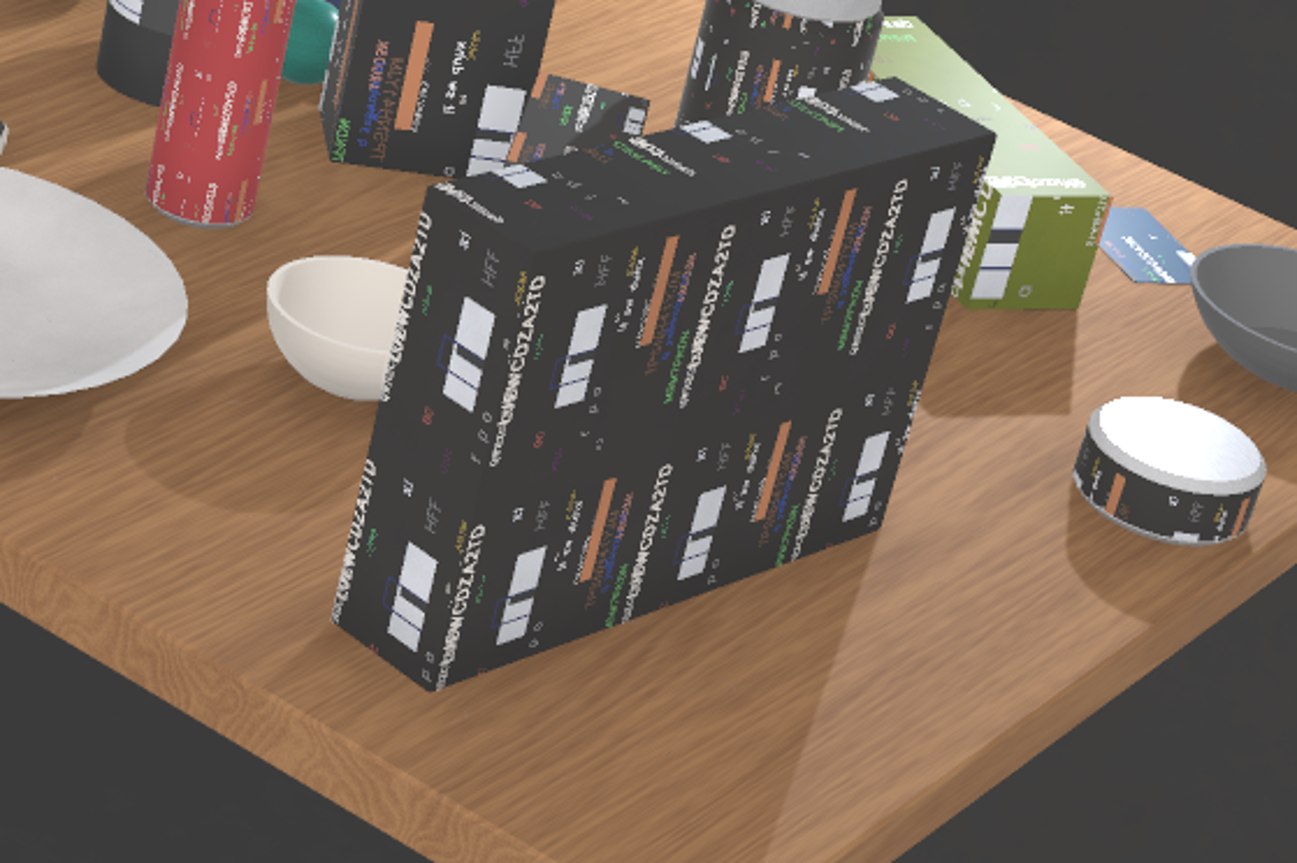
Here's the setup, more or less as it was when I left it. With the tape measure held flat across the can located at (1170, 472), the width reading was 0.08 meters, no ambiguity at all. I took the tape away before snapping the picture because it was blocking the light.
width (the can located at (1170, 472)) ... 0.08 meters
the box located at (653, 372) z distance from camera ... 1.49 meters
